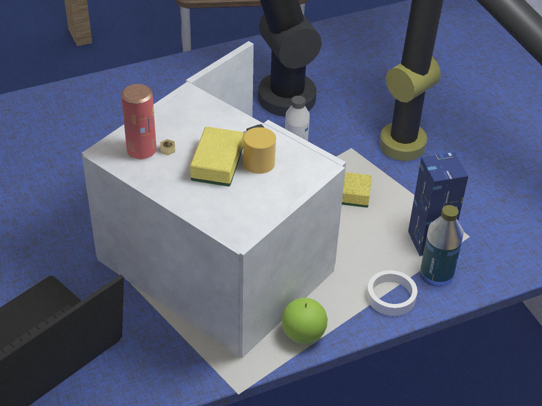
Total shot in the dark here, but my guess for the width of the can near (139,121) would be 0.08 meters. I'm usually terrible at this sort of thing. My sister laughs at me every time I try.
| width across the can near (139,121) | 0.05 meters |
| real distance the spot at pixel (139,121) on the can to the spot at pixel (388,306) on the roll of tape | 0.58 meters |
